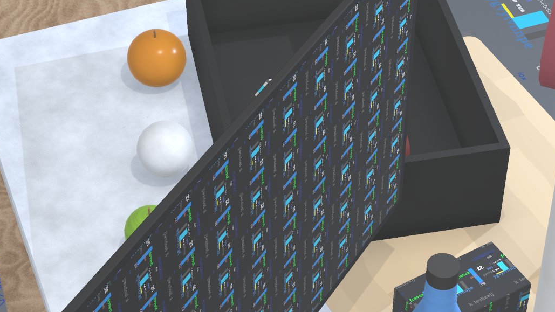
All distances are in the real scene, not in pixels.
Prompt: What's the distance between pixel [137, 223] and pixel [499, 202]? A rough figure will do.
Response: approx 41cm

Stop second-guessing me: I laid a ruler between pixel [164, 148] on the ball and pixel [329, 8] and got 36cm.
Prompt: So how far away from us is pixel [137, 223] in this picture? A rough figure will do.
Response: Depth: 162cm.

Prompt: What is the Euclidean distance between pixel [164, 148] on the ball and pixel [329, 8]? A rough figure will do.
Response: It's 36cm.

